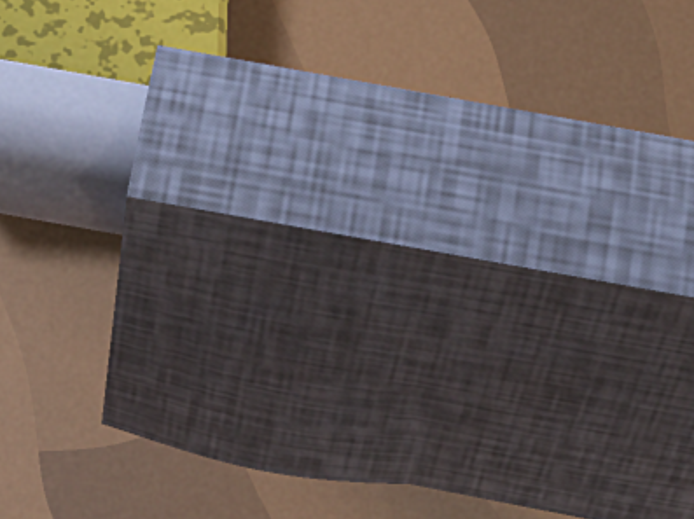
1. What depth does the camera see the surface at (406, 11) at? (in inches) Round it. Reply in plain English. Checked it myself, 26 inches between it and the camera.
The depth is 26 inches.
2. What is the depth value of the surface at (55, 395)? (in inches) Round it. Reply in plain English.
It's 24 inches away.
